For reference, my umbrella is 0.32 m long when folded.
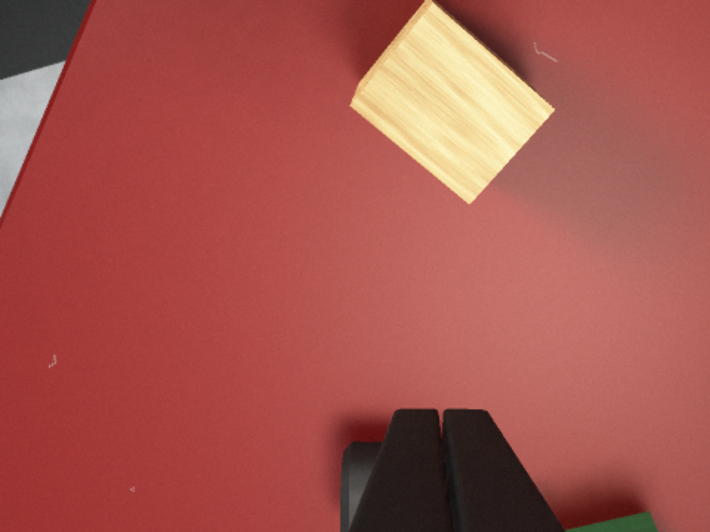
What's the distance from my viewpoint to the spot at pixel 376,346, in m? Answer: The spot at pixel 376,346 sits about 0.271 m away.
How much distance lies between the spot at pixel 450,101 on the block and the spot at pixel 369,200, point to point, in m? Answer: roughly 0.059 m
